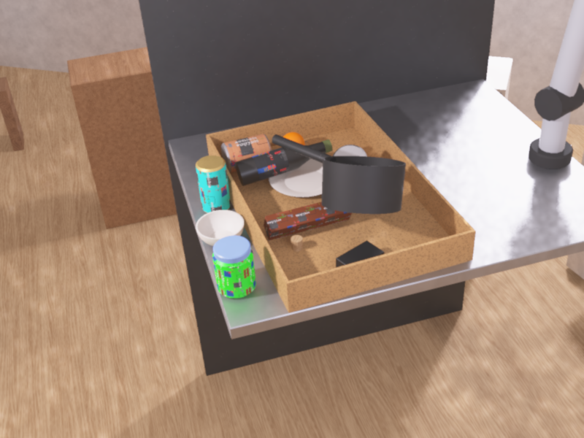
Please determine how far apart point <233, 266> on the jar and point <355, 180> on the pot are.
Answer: 0.29 meters
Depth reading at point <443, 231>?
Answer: 1.64 meters
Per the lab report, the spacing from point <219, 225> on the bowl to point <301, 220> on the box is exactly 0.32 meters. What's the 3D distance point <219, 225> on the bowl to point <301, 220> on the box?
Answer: 0.32 meters
